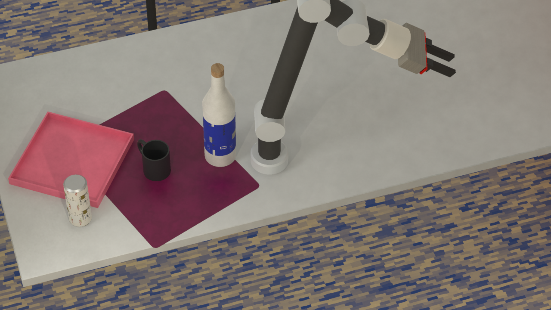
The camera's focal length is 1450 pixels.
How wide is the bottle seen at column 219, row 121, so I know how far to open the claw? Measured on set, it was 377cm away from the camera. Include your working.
Depth ≈ 377.0 cm (given)
Edge pixels: (202, 115), (235, 114)
Span in pixels = sqrt((235 - 202)^2 + (115 - 114)^2) = 33 px
Real span = depth * span in pixels / focal length = 377.0 * 33 / 1450 = 8.6 cm
